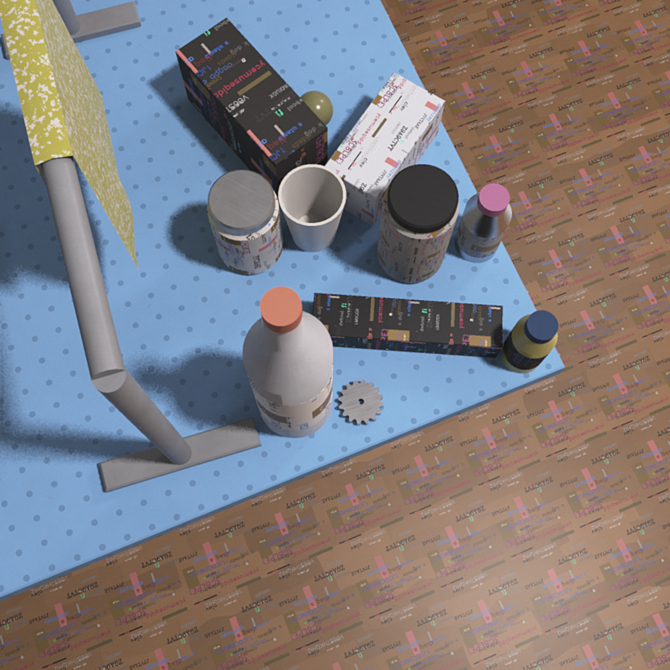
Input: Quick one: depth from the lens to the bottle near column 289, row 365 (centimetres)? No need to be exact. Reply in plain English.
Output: 70 centimetres.
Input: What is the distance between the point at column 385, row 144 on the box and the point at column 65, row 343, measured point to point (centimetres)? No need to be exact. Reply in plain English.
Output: Looks like 40 centimetres.
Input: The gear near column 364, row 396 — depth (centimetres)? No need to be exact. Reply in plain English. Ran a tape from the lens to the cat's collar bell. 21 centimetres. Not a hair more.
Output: Estimated at 91 centimetres.
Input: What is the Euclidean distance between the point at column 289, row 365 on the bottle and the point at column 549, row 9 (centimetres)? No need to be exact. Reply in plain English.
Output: Roughly 177 centimetres.
